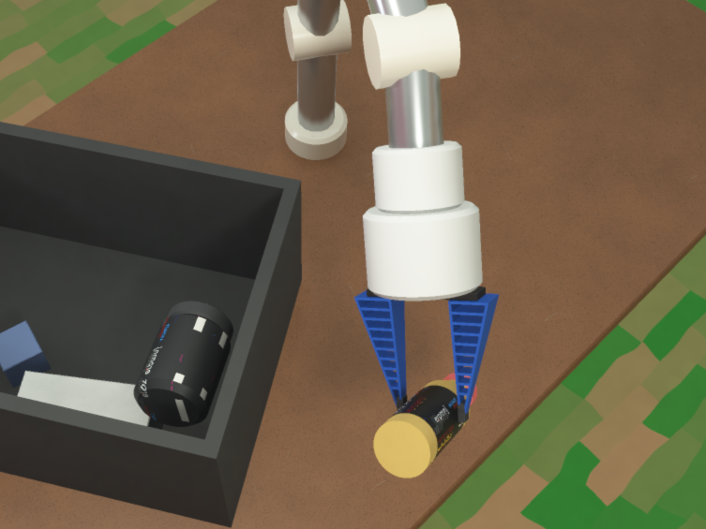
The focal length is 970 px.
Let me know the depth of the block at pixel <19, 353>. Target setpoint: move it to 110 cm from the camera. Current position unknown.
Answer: 88.5 cm
